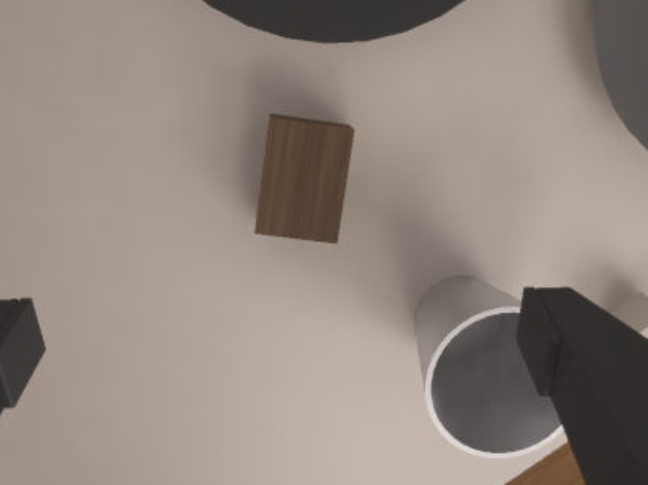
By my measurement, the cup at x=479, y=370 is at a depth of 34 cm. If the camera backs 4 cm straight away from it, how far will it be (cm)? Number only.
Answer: 38
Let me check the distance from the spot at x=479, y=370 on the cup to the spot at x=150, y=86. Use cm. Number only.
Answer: 22
